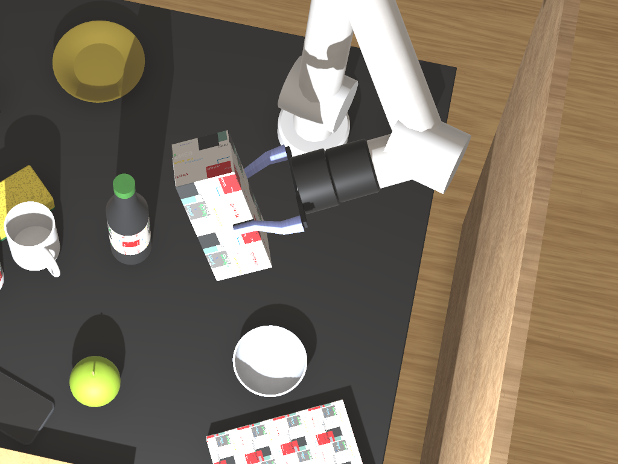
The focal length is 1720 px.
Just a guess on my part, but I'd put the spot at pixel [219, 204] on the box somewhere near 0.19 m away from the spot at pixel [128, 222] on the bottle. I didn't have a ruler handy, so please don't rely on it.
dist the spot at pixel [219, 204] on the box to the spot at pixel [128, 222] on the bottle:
0.26 m.
